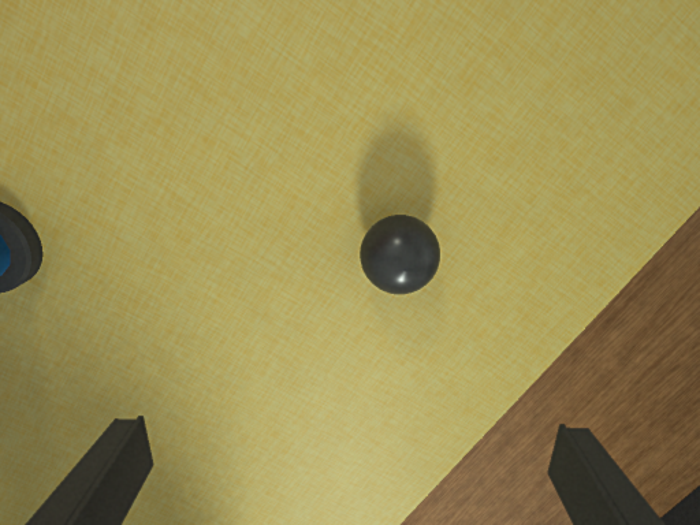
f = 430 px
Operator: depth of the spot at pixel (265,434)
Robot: Depth: 0.507 m.
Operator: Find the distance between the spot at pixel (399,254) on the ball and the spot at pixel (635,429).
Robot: It's about 1.772 m.
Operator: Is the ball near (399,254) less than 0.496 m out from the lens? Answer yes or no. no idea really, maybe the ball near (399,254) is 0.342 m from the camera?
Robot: Yes.
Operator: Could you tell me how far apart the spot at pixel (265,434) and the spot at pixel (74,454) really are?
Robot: About 0.228 m apart.
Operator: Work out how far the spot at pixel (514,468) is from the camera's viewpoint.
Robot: It's about 1.676 m away.
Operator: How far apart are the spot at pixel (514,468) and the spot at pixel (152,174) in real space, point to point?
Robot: 1.766 m
